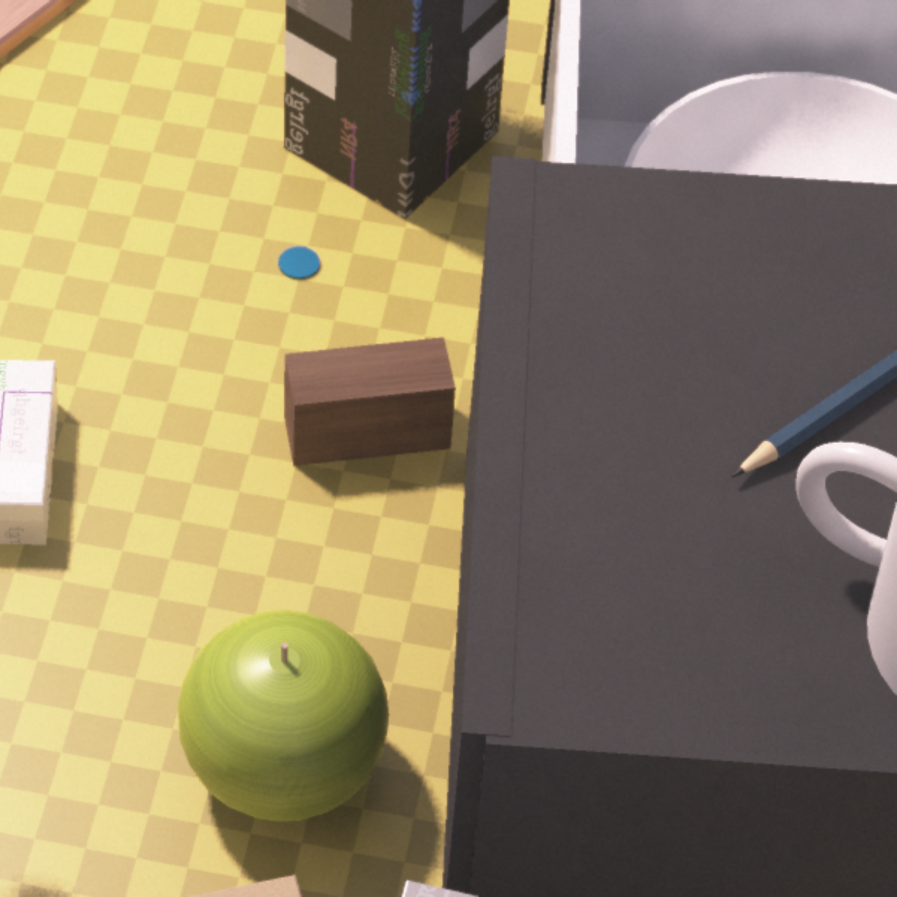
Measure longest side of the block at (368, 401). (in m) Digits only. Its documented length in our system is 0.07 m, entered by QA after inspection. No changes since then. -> 0.07
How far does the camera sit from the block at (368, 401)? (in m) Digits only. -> 1.32
